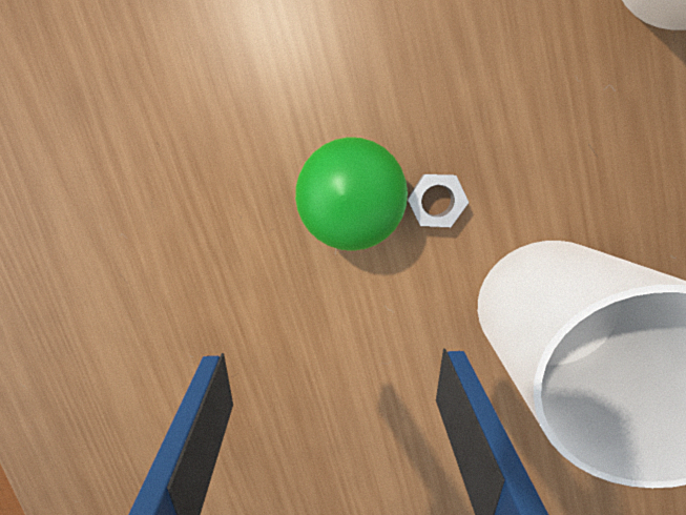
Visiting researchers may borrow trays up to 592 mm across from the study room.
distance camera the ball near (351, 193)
Somewhere near 180 mm.
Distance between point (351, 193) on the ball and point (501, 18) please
About 146 mm, straight-line.
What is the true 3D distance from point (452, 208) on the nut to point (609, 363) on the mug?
Roughly 137 mm.
